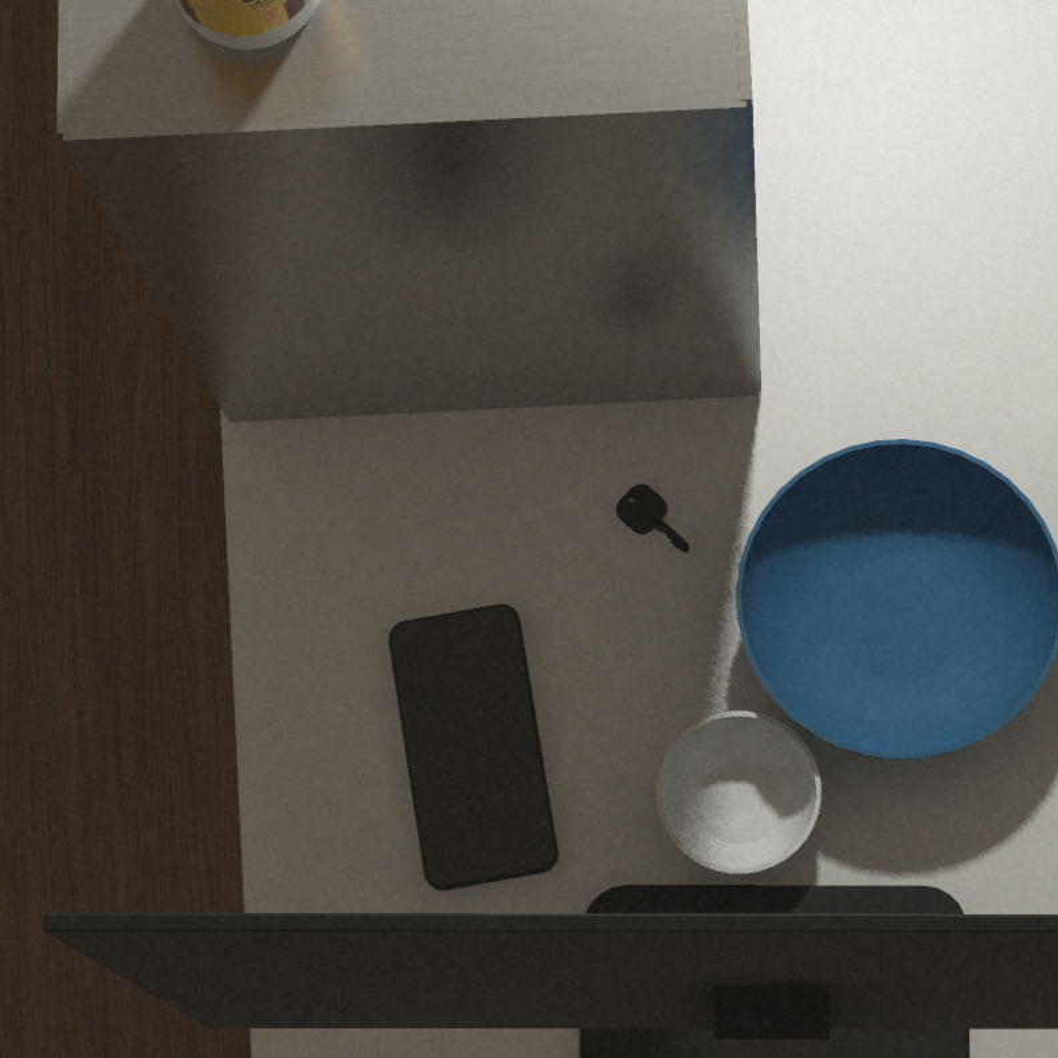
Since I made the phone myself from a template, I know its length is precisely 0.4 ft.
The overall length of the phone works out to 0.4 ft.
